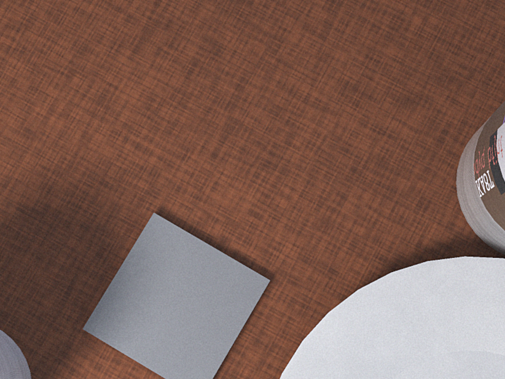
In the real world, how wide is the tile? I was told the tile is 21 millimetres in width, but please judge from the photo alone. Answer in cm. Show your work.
Depth ≈ 49.4 cm
Endpoints: (118, 270), (235, 340)
Span in pixels = √((235 - 118)² + (340 - 270)²) = 136 px
Focal length ≈ 910 px
True span = depth · span in pixels / focal length = 49.4 · 136 / 910 = 7.4 cm
